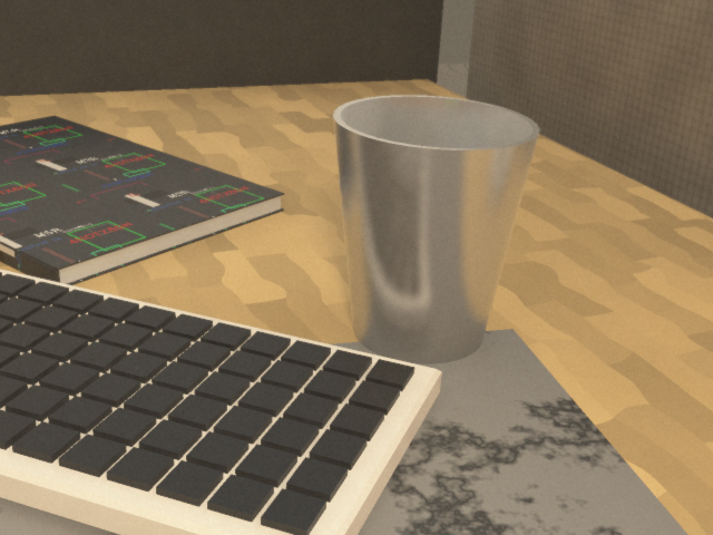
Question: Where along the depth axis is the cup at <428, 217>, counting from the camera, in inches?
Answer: approx. 14.9 inches

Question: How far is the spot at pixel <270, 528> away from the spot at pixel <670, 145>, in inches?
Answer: approx. 21.9 inches

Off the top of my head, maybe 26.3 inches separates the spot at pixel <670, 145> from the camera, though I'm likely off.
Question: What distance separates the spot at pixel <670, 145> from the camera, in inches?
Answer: approx. 28.9 inches

